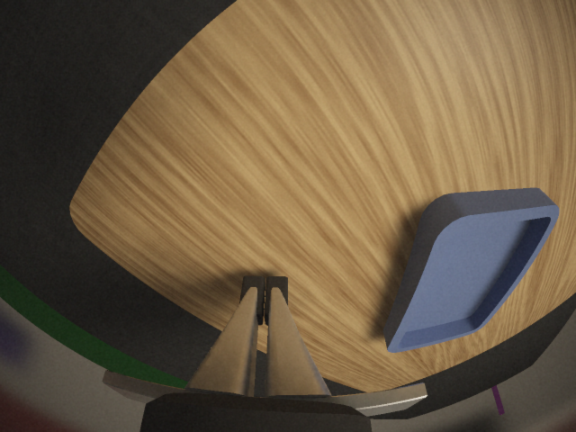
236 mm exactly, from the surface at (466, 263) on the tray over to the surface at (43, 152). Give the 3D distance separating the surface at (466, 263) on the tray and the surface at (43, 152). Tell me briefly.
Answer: It comes to 236 mm.
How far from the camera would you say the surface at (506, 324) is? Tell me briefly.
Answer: That's 206 mm.
